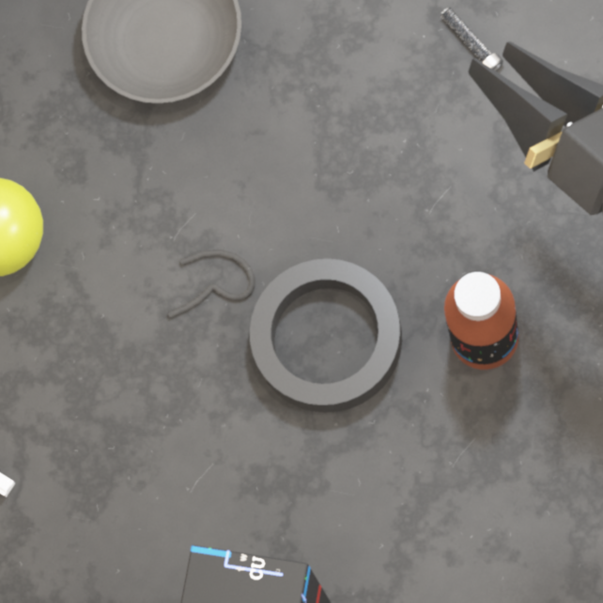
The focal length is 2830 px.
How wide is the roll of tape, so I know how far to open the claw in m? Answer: roughly 0.1 m
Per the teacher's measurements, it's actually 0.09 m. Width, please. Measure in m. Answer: 0.09 m
